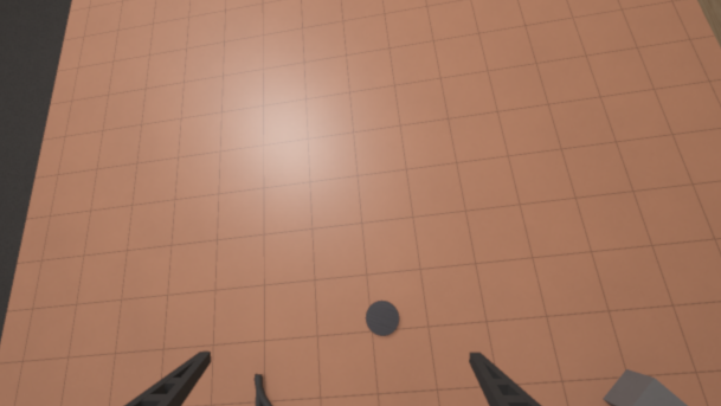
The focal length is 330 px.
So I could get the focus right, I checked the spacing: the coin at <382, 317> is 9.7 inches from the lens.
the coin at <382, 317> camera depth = 9.7 inches
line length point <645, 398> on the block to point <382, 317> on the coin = 6.4 inches
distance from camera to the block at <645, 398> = 7.6 inches
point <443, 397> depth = 9 inches
